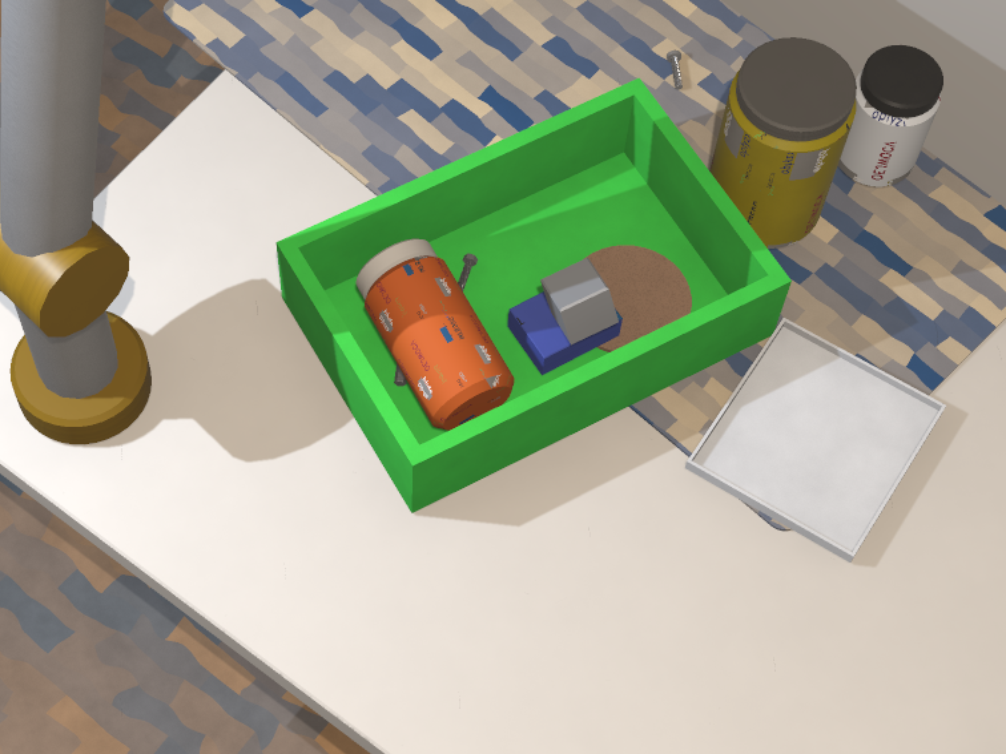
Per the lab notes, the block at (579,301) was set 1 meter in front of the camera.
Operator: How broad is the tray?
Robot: 0.1 meters
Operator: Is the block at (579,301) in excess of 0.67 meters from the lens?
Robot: yep
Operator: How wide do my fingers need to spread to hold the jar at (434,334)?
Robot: 0.05 meters
